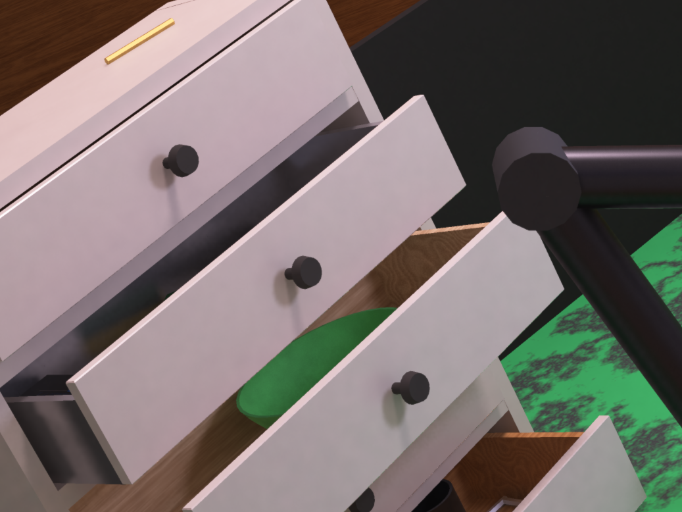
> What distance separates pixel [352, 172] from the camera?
About 1.66 meters.
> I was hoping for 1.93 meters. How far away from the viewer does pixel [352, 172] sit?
About 1.66 meters.
